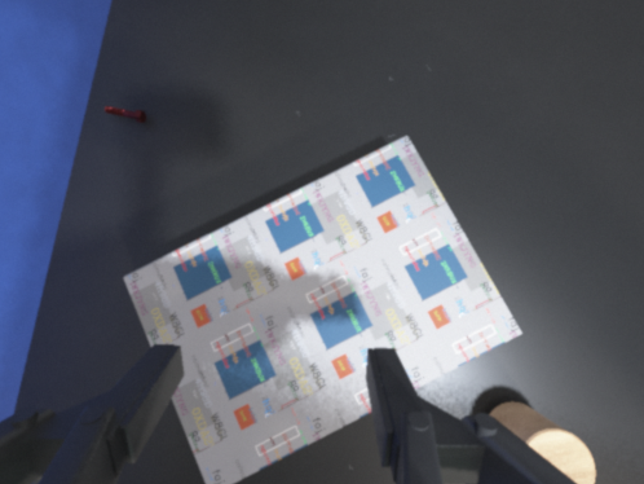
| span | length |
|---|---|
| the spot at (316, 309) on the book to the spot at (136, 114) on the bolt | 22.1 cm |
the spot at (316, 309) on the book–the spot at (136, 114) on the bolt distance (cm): 22.1
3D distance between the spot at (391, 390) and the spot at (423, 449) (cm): 2.4
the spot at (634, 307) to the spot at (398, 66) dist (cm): 26.2
